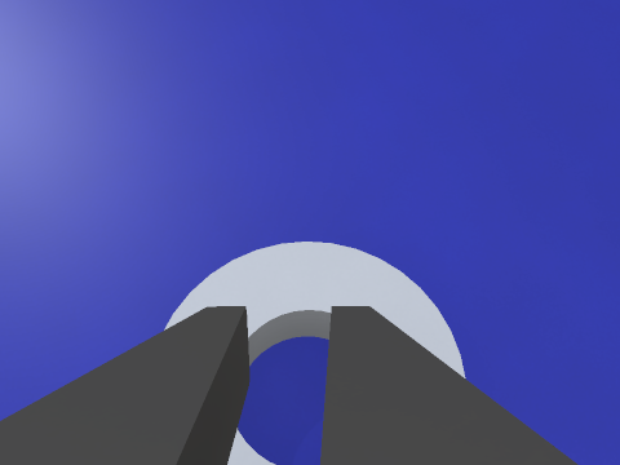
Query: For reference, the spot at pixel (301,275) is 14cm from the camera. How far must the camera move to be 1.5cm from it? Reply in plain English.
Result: That comes to 12.5cm.
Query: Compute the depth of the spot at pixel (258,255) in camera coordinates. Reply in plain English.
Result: The depth is 14.2cm.
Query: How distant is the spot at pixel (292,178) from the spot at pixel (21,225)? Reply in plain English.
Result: It comes to 6.8cm.
